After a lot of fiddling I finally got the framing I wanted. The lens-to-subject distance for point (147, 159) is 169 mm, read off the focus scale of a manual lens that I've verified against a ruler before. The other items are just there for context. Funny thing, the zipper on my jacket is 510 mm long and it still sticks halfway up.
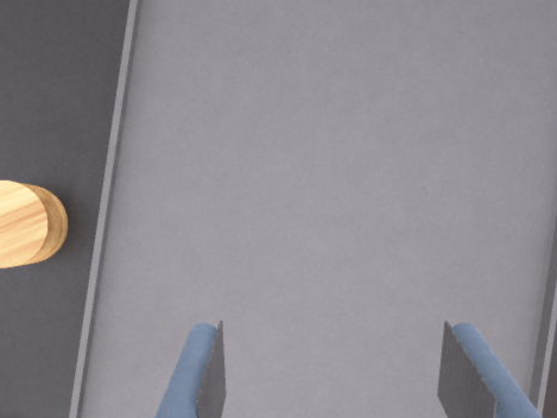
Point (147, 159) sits 169 mm from the camera.
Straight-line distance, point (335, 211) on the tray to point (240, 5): 78 mm.
